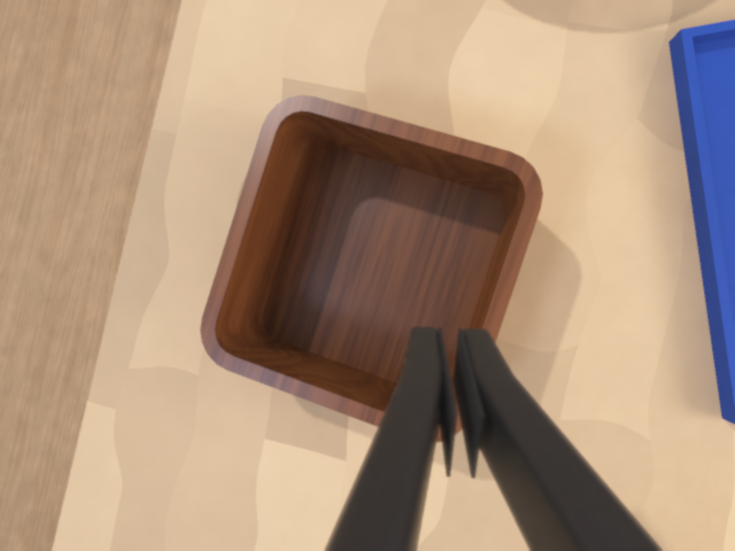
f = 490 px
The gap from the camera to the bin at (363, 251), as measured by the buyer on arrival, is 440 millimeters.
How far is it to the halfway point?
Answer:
That comes to 220 millimeters.
